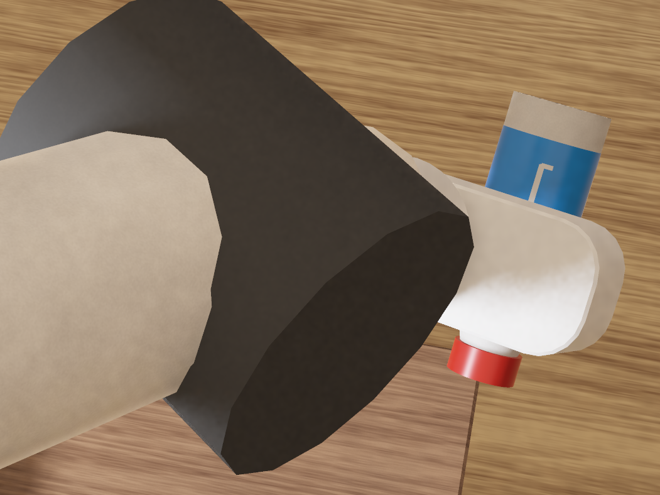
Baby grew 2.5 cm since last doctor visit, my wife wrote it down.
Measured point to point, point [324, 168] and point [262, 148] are 1.8 cm apart.
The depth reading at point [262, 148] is 45.2 cm.
